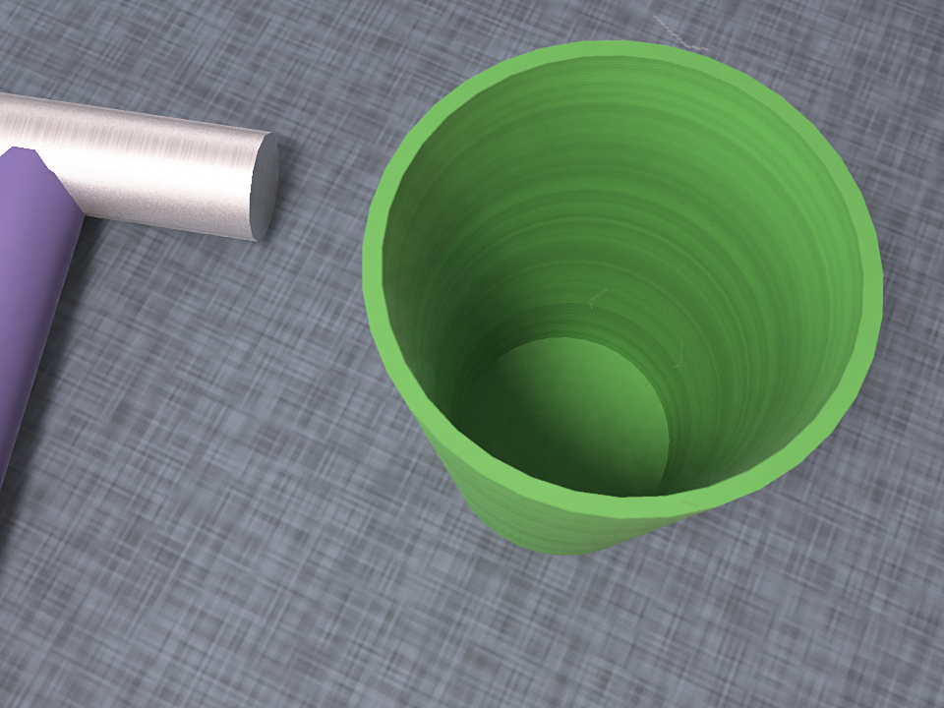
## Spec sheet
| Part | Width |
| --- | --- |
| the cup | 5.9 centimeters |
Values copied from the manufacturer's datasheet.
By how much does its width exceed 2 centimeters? 3.9 centimeters
